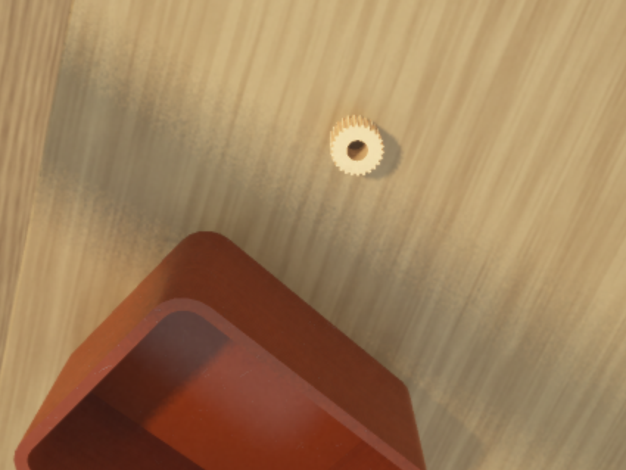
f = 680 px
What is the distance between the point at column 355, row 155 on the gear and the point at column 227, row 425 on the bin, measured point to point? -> That's roughly 7.8 in.
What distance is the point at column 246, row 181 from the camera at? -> About 14.9 in.
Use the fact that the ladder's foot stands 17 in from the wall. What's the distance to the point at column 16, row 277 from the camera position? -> 50.8 in.
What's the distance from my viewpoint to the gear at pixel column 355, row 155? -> That's 14.2 in.
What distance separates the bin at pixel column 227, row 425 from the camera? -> The bin at pixel column 227, row 425 sits about 17.3 in away.
